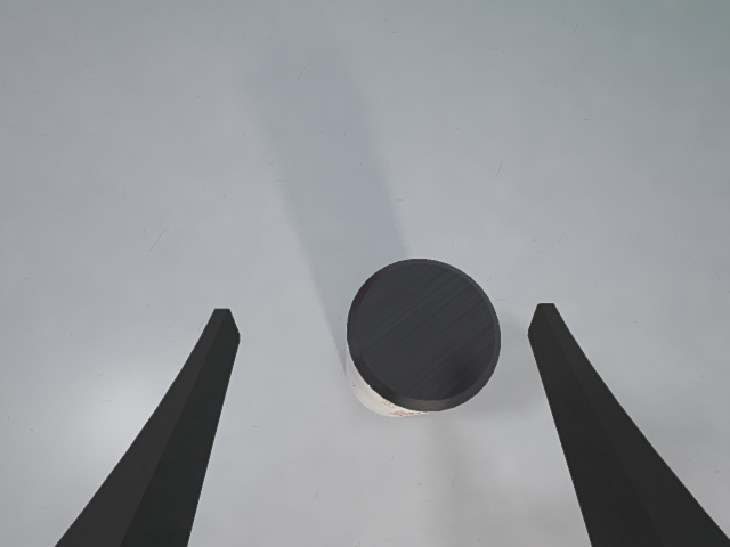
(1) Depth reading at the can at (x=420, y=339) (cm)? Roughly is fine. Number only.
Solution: 16
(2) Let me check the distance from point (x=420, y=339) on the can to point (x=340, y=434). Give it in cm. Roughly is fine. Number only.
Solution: 13
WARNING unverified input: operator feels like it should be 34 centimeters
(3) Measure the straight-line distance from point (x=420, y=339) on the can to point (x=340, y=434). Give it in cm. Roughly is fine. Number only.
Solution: 13
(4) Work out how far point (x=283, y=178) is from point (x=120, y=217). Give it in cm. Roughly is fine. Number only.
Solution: 13
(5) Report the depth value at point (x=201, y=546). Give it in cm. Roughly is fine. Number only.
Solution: 24
